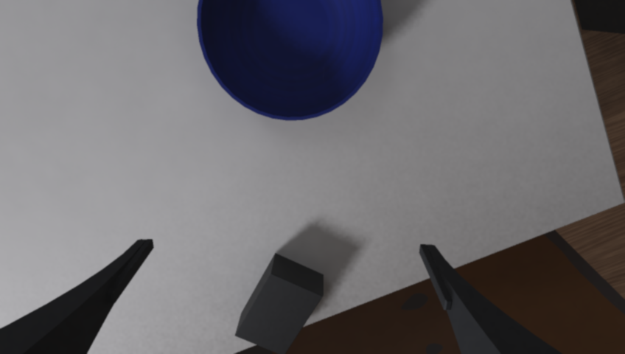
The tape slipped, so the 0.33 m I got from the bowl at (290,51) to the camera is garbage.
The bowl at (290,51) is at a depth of 0.356 m.
